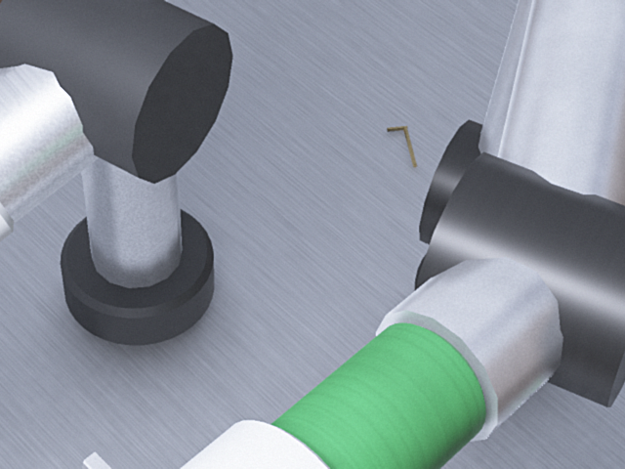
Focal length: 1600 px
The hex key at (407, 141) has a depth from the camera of 108 cm.
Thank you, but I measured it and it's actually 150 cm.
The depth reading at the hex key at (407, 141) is 150 cm.
